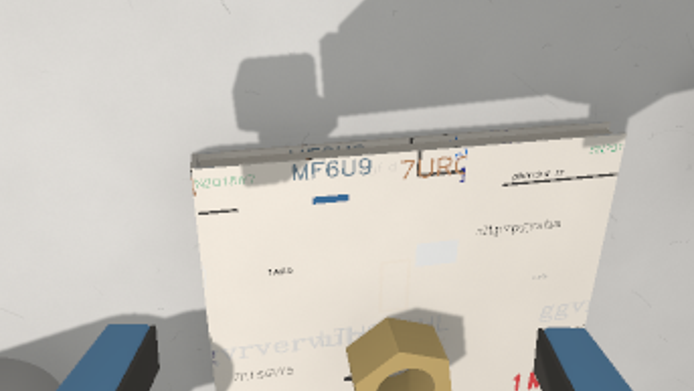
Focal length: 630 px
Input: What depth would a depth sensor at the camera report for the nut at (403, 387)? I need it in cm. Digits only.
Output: 23.2
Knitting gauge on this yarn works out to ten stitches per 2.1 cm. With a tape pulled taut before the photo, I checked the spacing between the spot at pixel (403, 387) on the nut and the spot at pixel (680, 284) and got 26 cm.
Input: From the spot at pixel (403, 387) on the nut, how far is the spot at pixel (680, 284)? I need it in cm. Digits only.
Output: 26
